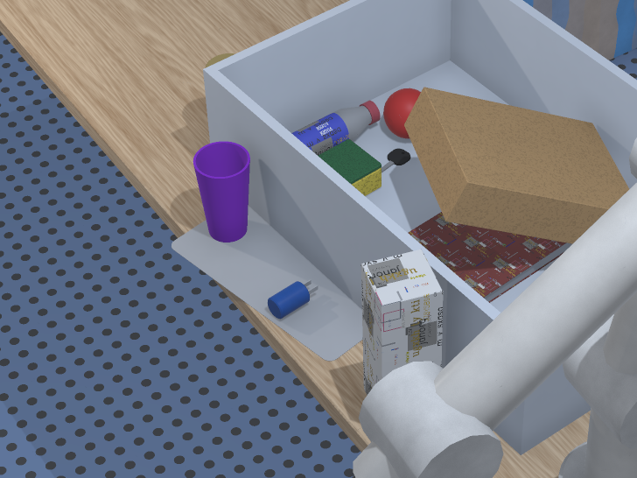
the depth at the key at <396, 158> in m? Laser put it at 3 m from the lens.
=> 3 m
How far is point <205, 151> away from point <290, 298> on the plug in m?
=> 0.28 m
